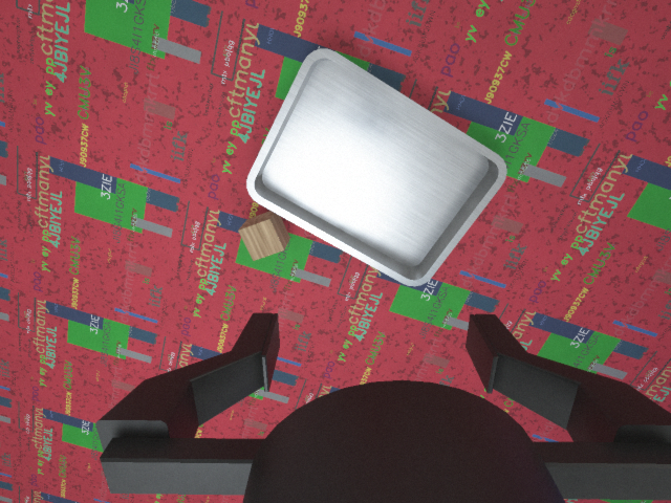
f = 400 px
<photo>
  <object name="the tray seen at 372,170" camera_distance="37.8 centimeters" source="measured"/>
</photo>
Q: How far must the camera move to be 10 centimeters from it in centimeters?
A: 27.8 centimeters
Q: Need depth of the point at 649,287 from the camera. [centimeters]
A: 40.7 centimeters
